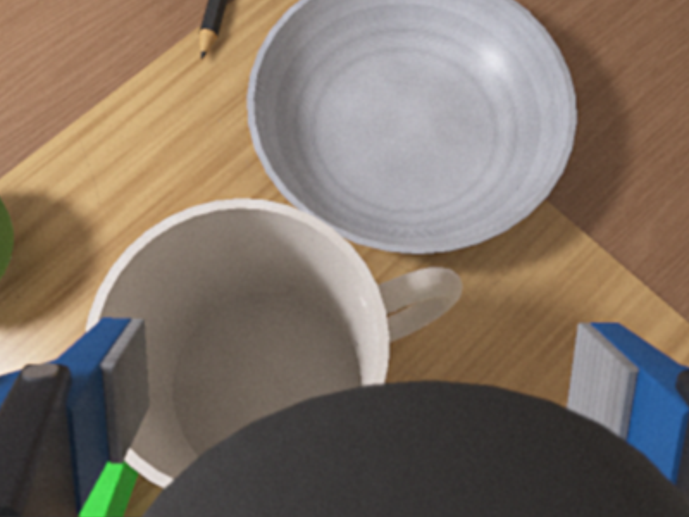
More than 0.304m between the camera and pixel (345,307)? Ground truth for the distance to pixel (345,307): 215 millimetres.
no

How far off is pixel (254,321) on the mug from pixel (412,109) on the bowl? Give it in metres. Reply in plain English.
In the real scene, pixel (412,109) on the bowl and pixel (254,321) on the mug are separated by 0.111m, point to point.

